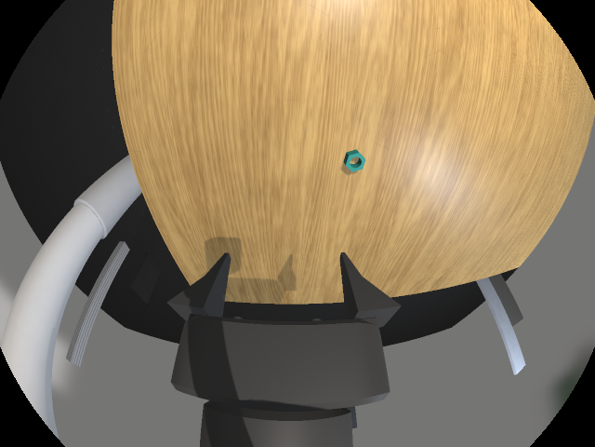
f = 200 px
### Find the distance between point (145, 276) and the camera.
131.2 cm

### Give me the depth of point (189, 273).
32.5 cm

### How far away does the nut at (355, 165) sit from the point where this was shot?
19.8 cm

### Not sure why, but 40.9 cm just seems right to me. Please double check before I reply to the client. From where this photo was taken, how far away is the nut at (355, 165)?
19.8 cm

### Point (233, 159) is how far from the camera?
19.4 cm

